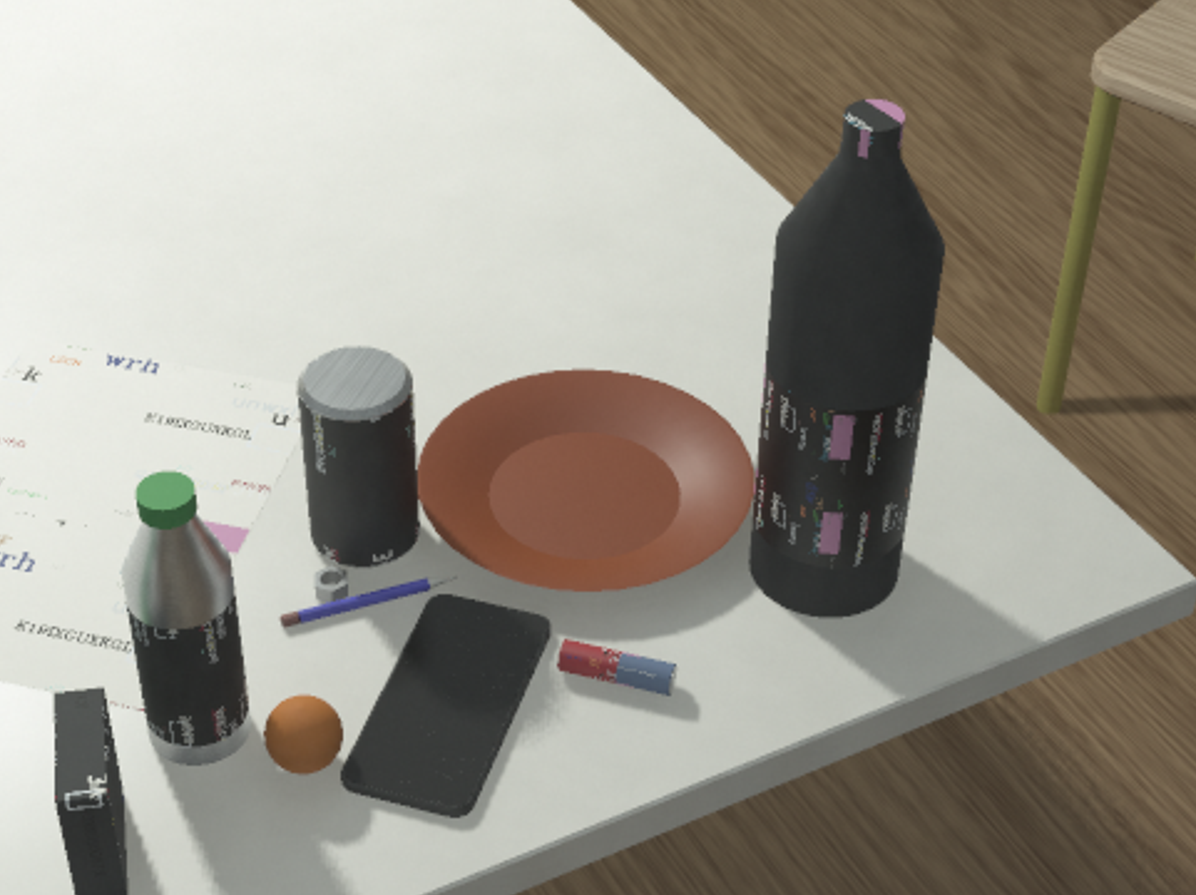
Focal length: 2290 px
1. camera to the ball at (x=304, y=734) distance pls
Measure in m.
Around 1.22 m.
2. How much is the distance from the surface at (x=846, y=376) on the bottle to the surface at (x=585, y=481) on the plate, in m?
That's roughly 0.25 m.
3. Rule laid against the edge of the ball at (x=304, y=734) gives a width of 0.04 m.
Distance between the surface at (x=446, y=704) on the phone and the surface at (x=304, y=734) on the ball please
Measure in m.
It comes to 0.09 m.
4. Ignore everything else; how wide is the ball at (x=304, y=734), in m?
According to the information above, 0.04 m.
